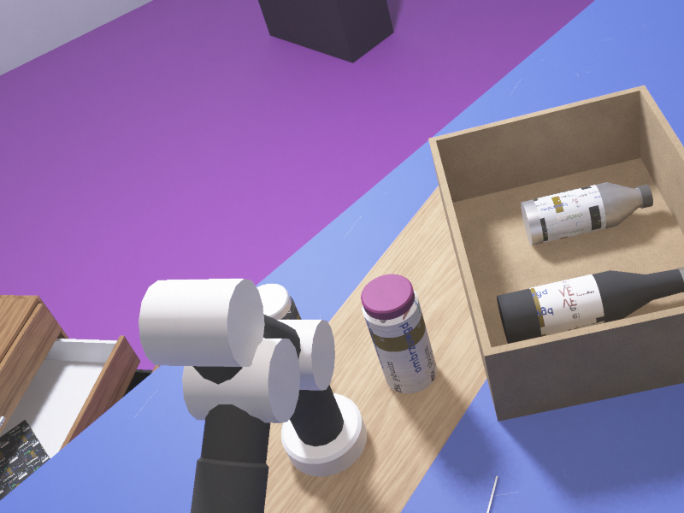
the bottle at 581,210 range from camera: 1.109 metres.
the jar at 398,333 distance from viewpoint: 0.952 metres.
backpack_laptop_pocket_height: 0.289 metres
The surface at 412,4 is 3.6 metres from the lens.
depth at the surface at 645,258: 1.089 metres.
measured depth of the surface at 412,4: 3.6 metres.
